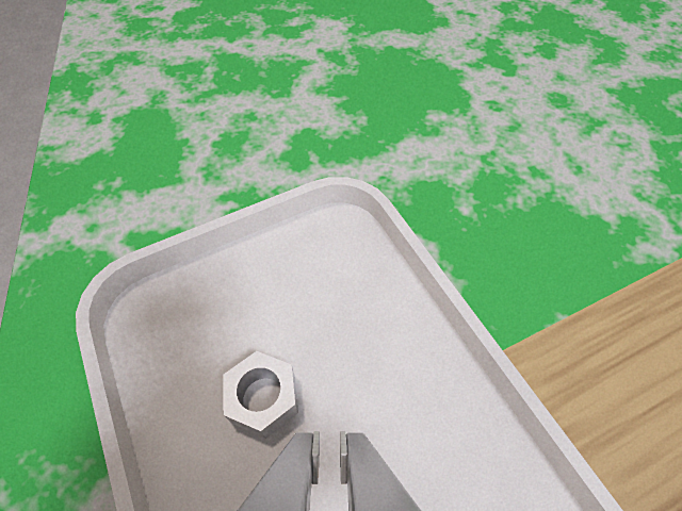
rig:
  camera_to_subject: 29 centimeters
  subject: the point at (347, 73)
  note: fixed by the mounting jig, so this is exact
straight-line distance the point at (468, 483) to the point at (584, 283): 10.7 centimeters
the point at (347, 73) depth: 29 centimeters
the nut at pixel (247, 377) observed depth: 17.3 centimeters
